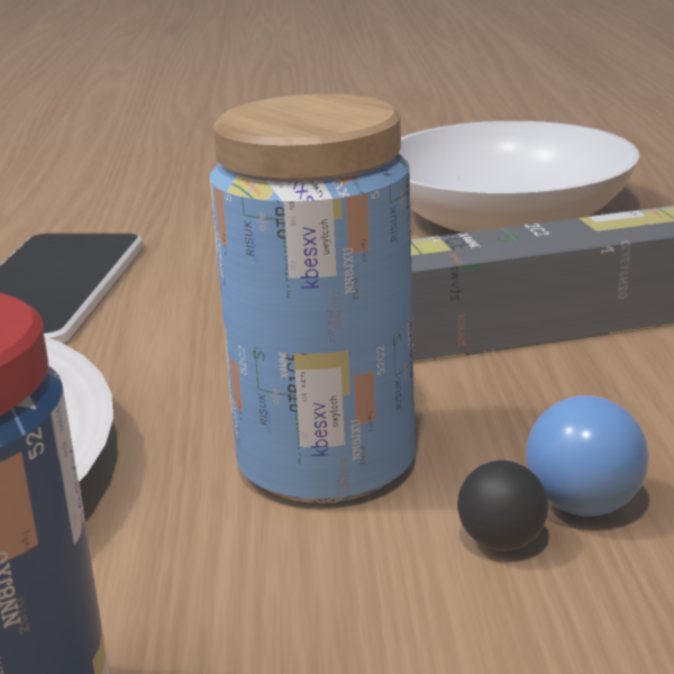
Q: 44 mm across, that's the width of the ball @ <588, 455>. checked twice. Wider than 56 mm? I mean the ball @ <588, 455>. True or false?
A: false
